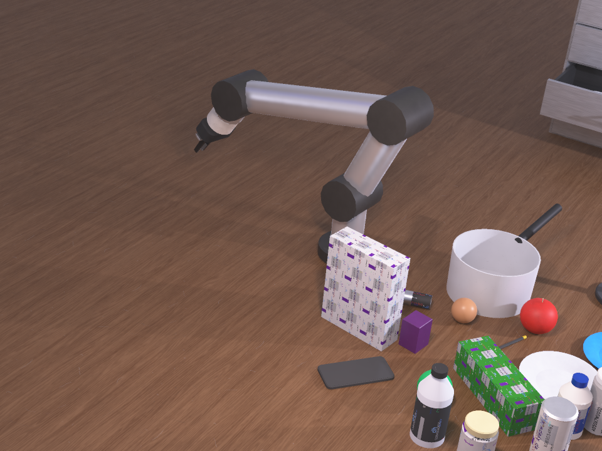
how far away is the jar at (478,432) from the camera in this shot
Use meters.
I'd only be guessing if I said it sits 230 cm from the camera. 1.72 metres.
